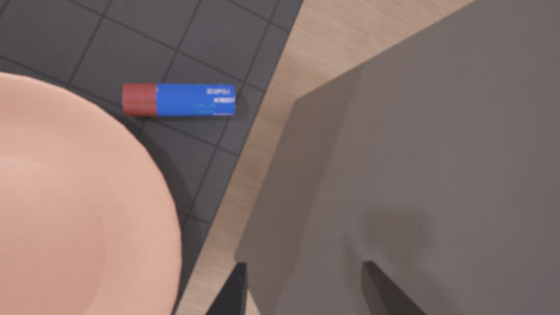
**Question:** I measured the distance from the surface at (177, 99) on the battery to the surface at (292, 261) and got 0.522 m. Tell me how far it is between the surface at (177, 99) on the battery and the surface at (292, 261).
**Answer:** It comes to 0.522 m.

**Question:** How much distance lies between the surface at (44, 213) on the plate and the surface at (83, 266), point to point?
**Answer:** It comes to 0.05 m.

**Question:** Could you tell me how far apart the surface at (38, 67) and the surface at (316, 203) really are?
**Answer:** Straight line: 0.544 m.

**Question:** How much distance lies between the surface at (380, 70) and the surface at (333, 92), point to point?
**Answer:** 0.212 m

